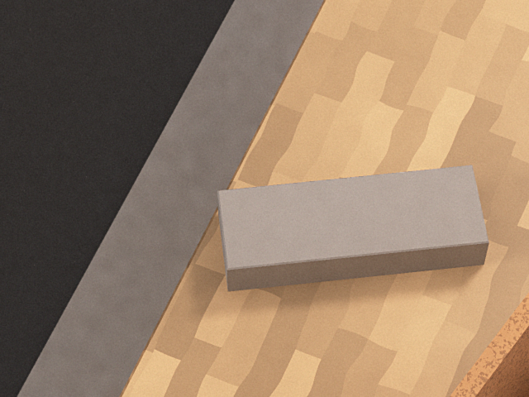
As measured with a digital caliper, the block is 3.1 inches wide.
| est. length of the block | 8.1 inches |
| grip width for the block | 3.1 inches |
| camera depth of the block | 52.5 inches |
